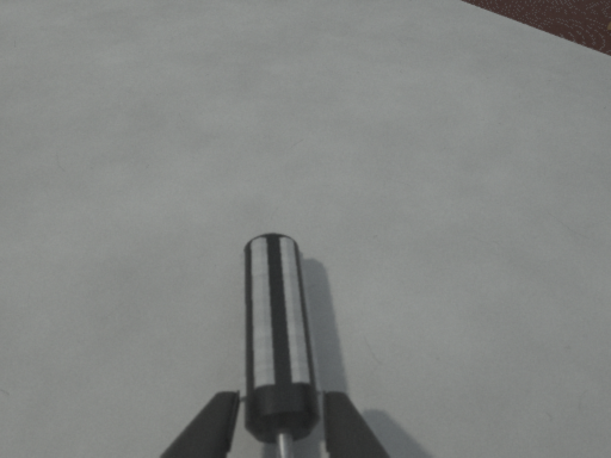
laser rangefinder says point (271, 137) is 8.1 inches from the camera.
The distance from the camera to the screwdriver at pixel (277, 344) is 4.2 inches.
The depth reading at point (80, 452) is 4.3 inches.
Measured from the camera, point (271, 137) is 8.1 inches away.
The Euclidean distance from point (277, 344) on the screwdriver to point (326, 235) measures 2.5 inches.
